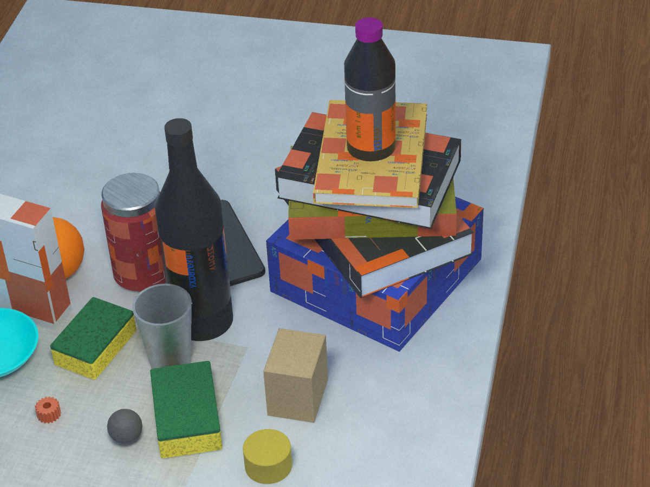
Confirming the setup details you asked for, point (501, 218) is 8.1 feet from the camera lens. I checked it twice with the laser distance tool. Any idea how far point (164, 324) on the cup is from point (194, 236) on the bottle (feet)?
0.4
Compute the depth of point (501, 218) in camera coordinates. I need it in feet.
8.1
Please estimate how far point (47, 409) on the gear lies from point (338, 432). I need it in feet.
1.4
